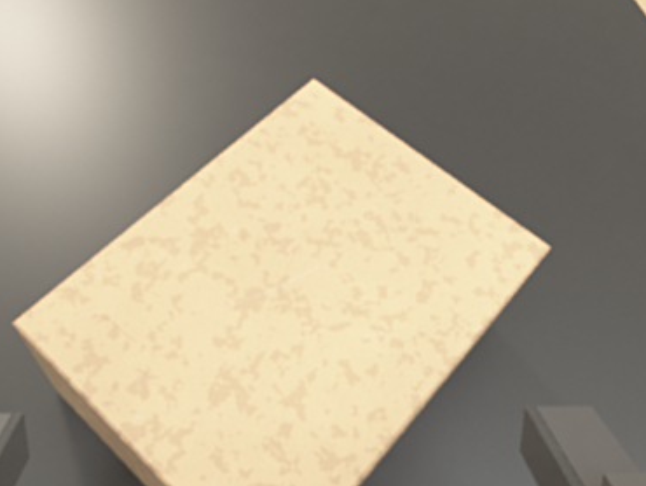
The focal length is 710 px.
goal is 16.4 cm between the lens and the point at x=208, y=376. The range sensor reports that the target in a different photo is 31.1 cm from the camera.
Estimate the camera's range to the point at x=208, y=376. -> 18.2 cm.
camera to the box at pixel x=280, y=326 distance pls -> 19.1 cm.
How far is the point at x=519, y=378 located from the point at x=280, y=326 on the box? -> 10.3 cm.
